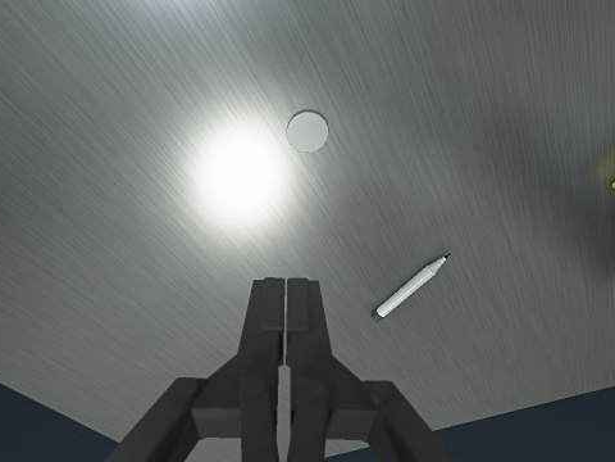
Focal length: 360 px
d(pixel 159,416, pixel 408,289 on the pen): 25 cm.
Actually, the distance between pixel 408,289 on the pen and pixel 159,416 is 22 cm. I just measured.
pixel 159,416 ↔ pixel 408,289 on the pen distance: 22 cm.
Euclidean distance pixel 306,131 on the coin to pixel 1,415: 236 cm.
